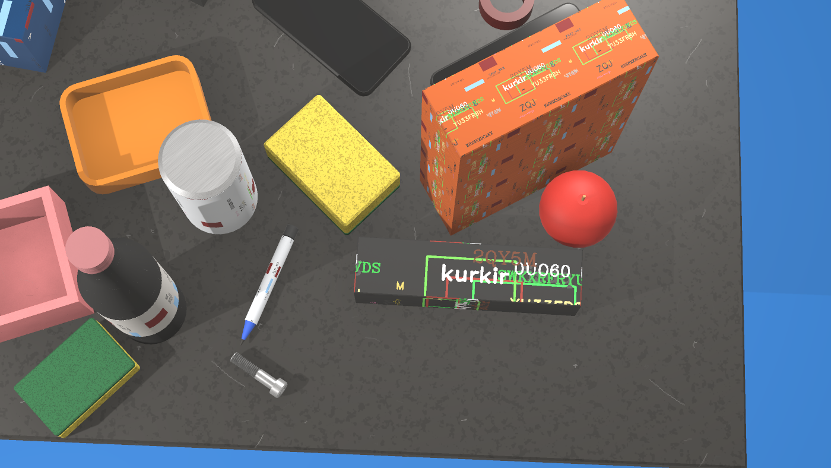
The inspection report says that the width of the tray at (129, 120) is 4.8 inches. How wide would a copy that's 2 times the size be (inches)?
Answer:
9.6 inches
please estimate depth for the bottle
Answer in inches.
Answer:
around 37.4 inches
